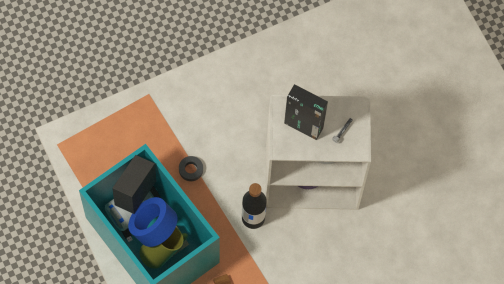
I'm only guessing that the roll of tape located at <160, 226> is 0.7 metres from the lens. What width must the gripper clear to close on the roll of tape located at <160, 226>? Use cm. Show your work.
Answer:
Distance from the camera ≈ 391.7 cm
Opposite edges: (137, 238), (168, 205)
Apparent span = √((168 − 137)² + (238 − 205)²) = 45 px
Focal length ≈ 1630 px
Actual span = distance from the camera × apparent span / focal length = 391.7 × 45 / 1630 = 10.8 cm
